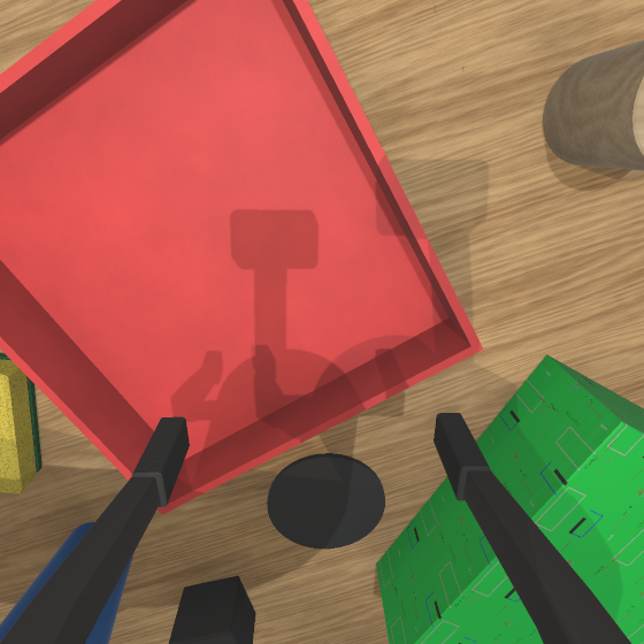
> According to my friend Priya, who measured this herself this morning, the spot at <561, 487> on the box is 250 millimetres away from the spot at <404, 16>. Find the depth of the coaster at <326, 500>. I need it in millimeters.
Roughly 325 millimetres.
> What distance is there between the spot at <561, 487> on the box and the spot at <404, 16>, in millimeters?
250 millimetres.
